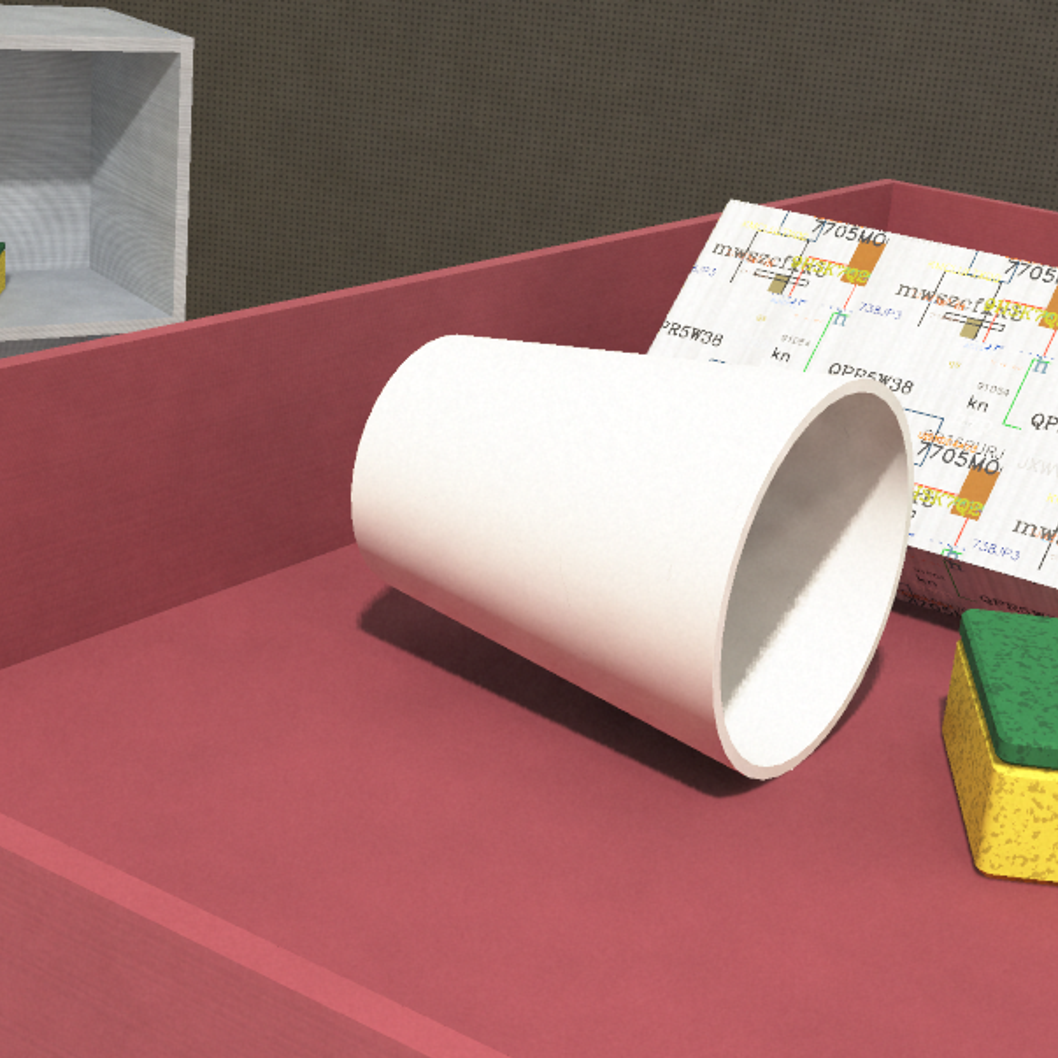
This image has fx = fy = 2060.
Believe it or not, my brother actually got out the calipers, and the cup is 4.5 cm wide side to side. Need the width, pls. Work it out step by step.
True size ~ 4.5 cm (given)
Answer: 4.5 cm
